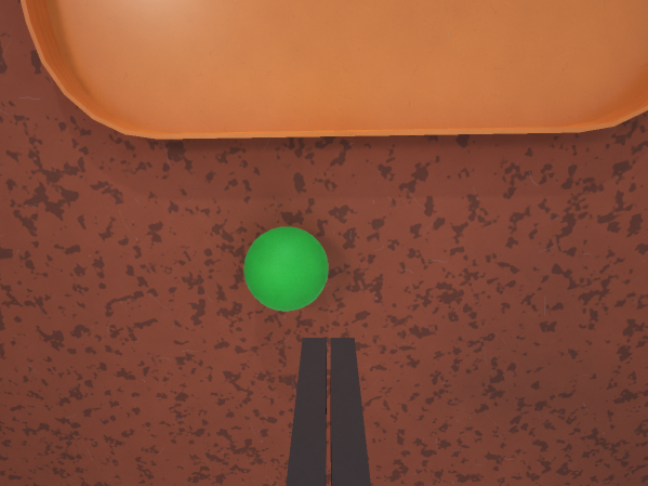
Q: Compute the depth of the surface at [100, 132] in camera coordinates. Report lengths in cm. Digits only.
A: 18.6
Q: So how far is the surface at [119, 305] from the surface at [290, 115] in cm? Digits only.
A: 15.3
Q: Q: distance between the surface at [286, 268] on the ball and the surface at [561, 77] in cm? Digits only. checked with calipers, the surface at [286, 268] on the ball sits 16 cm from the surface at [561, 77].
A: 16
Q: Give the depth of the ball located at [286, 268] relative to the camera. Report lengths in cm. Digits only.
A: 17
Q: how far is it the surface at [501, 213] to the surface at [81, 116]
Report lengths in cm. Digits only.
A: 22.9
